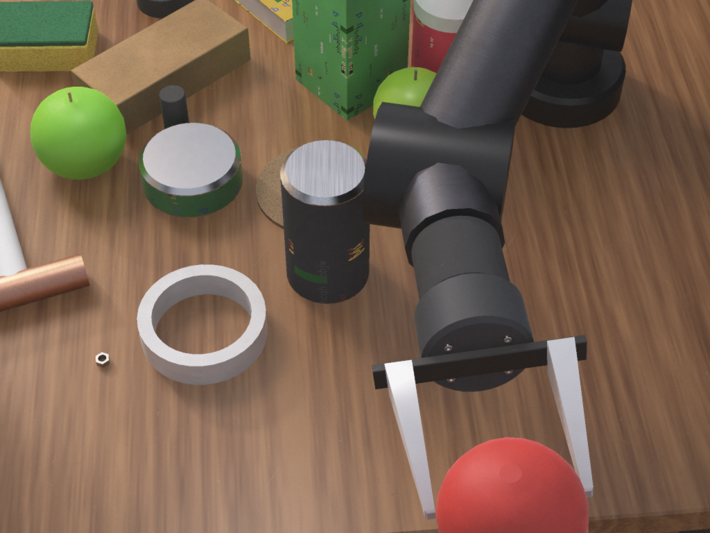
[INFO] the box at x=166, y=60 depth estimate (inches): 43.9
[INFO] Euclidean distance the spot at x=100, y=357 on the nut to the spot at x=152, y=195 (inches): 6.1
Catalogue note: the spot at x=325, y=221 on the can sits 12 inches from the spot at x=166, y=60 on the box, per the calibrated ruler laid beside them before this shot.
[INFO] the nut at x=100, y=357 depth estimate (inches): 38.9
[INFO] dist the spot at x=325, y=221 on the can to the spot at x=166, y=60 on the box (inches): 12
